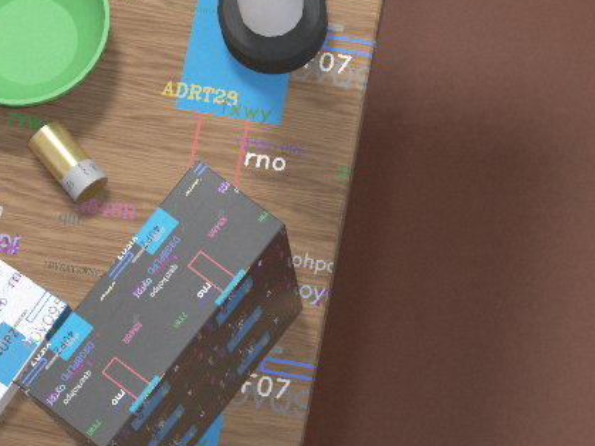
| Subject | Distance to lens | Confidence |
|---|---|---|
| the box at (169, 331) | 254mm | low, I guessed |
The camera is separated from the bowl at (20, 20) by 1341mm.
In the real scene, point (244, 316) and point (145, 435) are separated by 89mm, point to point.
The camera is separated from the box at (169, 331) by 1070mm.
